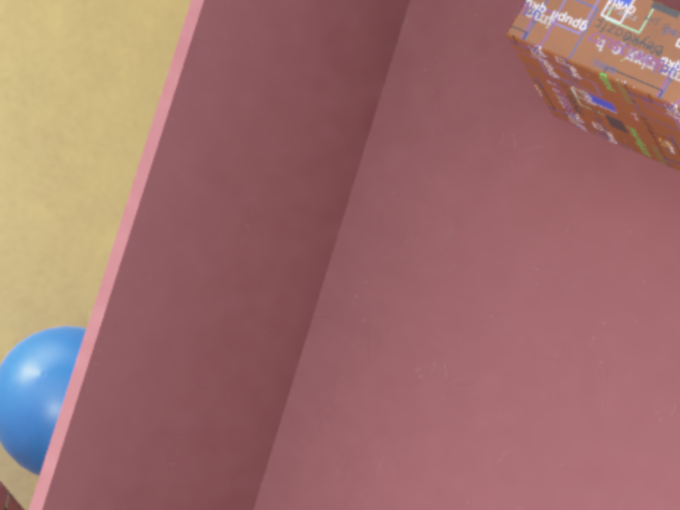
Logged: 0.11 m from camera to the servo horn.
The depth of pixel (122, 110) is 3.13 m.
